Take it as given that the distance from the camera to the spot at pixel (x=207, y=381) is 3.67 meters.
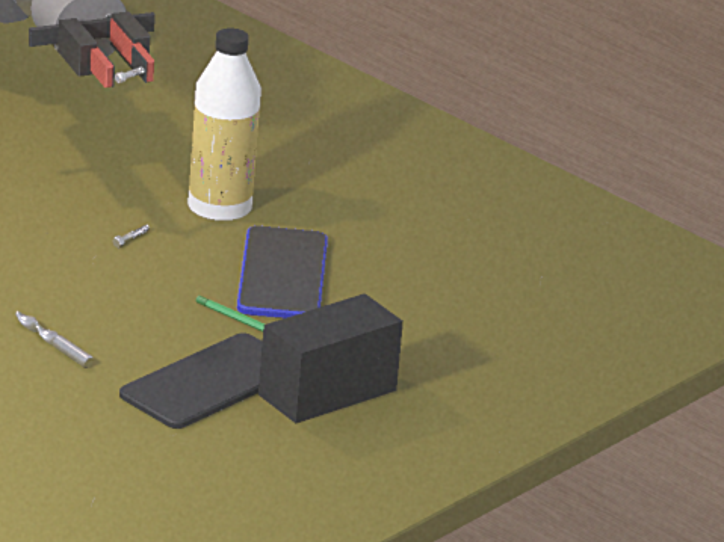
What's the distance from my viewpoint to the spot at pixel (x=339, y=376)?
3.65 meters

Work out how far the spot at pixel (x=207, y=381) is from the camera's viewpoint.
3.67 meters

